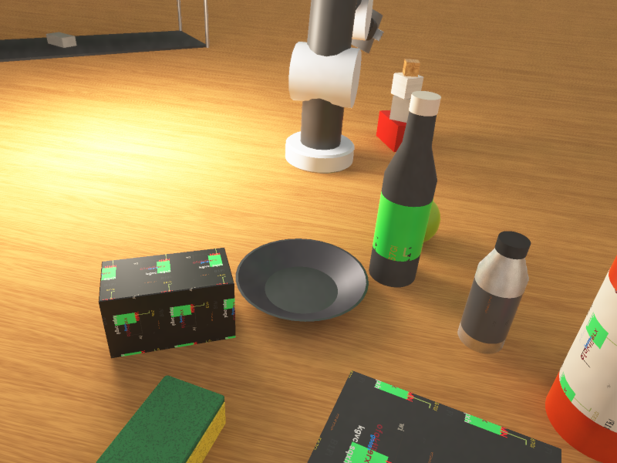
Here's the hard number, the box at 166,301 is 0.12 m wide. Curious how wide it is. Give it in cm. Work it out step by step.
Physical size = 12.0 cm, as given
So the width is 12.0 cm.
